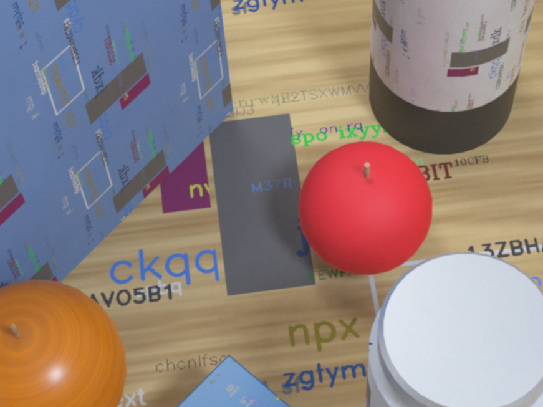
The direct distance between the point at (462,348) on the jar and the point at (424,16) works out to 170 mm.
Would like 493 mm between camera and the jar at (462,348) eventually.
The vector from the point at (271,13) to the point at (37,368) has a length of 266 mm.
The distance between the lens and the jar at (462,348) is 472 mm.
